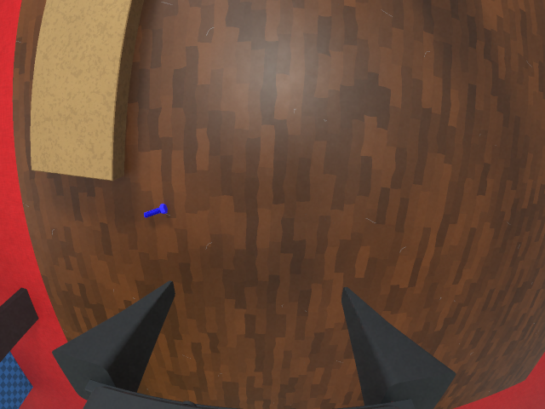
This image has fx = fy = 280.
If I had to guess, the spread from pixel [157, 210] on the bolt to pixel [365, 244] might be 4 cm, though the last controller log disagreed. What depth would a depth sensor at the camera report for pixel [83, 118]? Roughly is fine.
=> Looks like 19 cm.
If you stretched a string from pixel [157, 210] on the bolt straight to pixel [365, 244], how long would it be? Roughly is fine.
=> It's about 19 cm.
